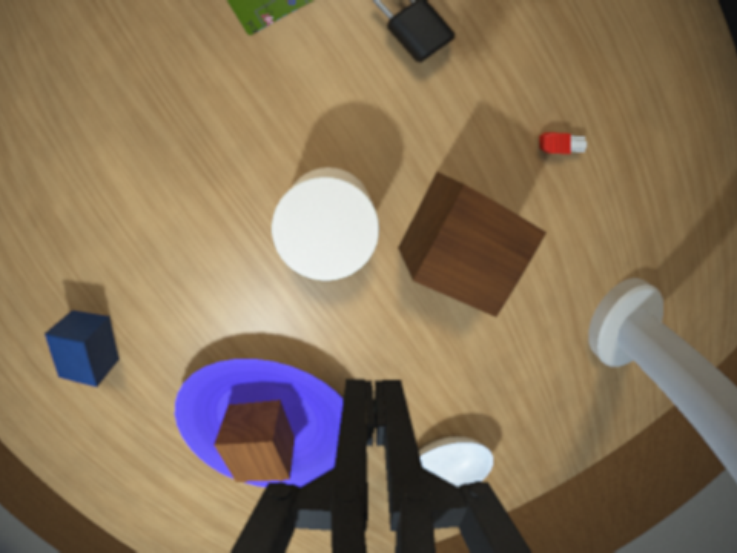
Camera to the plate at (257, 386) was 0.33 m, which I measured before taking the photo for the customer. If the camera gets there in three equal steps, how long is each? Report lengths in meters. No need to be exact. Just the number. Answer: 0.11
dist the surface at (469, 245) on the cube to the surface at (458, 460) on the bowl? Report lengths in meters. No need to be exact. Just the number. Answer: 0.29
